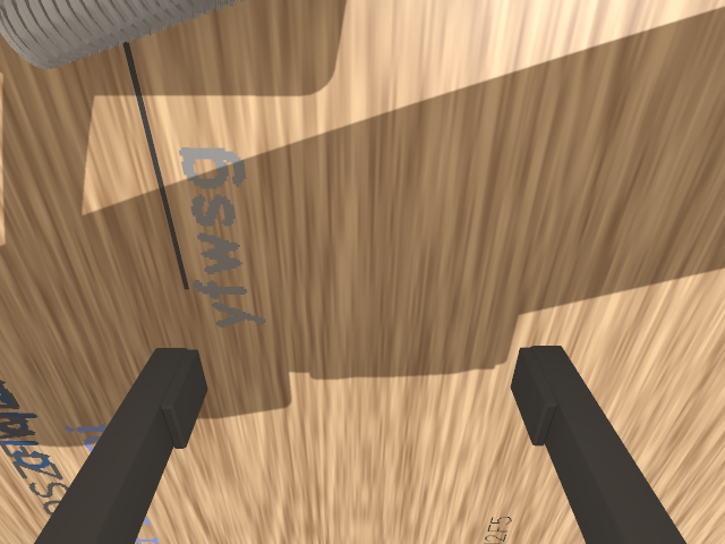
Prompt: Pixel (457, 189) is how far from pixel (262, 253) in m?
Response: 0.04 m.

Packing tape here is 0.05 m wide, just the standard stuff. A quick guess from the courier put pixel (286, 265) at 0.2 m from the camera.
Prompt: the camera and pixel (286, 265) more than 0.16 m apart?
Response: No.

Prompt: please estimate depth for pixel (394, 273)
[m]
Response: 0.1 m.

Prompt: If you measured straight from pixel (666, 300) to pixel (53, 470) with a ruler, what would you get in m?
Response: 0.19 m.

